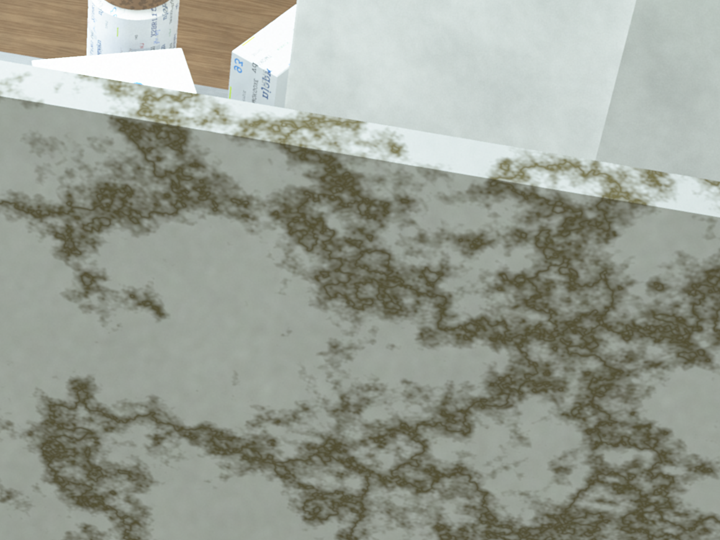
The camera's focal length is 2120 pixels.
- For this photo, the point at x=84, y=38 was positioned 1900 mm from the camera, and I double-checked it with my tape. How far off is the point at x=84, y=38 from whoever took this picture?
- 1900 mm
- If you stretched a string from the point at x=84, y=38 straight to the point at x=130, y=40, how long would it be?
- roughly 827 mm
